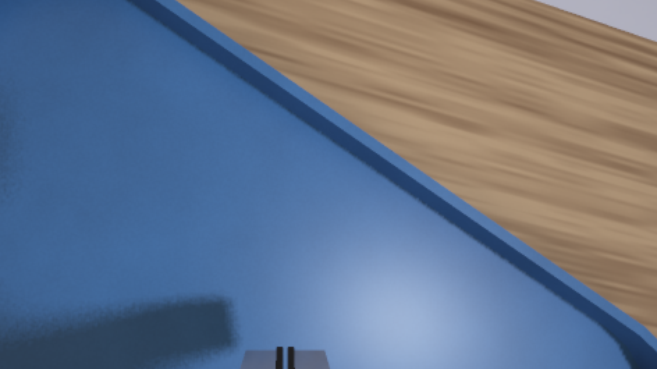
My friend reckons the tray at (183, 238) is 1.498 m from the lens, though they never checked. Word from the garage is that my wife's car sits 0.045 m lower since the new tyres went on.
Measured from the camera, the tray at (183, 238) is 0.121 m away.
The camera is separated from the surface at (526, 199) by 0.157 m.
